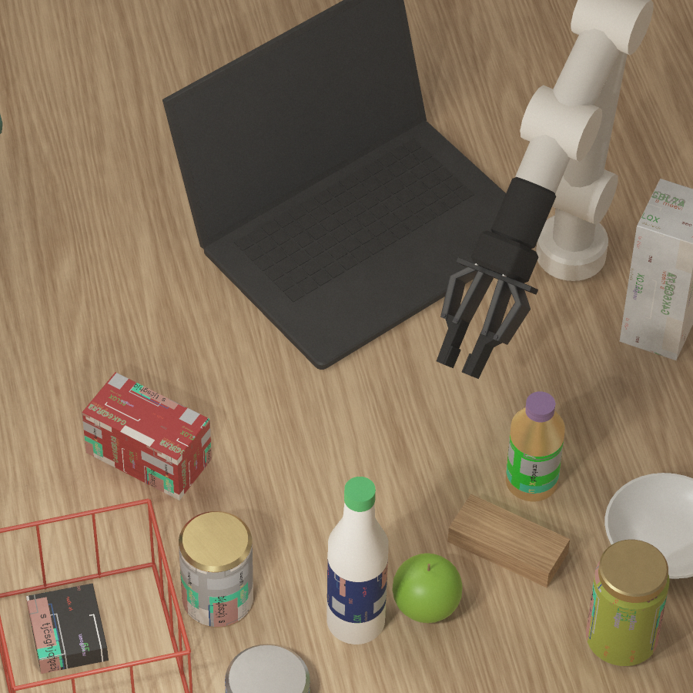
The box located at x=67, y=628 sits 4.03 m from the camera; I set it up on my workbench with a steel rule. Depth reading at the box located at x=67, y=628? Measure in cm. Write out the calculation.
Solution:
Depth ≈ 403.0 cm, as given
Answer: 403.0 cm
